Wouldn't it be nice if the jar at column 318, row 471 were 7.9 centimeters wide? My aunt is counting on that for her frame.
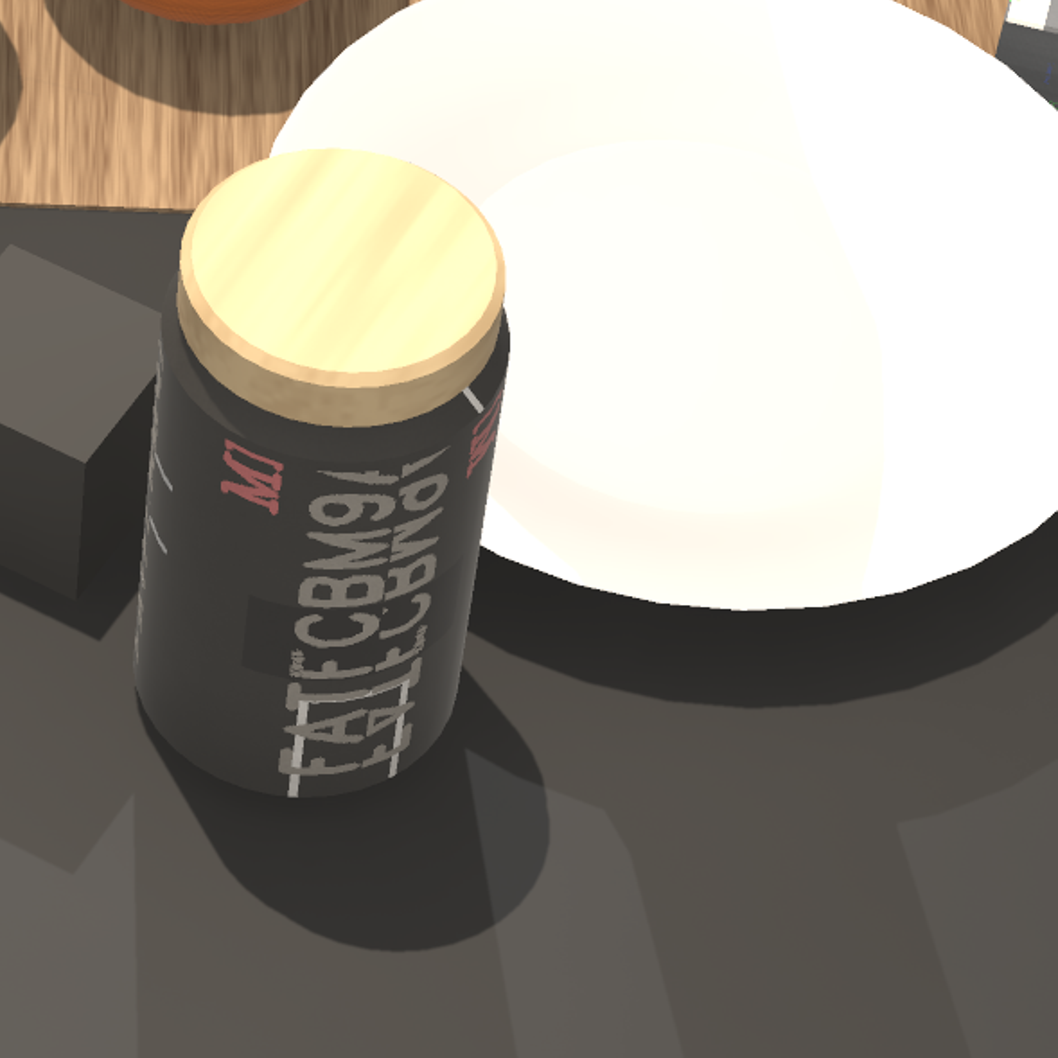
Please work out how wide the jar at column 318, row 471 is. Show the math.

Depth ≈ 100.2 cm
Endpoints: (149, 458), (487, 486)
Apparent size = sqrt((487 - 149)^2 + (486 - 458)^2) = 339 px
Focal length ≈ 5210 px
Real size = depth * apparent size / focal length = 100.2 * 339 / 5210 = 6.5 cm
